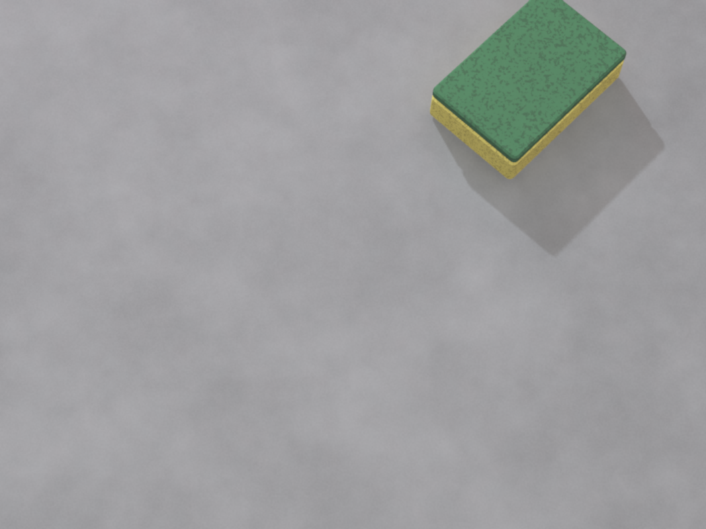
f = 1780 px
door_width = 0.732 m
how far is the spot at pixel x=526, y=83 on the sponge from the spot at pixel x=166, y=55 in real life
about 0.19 m
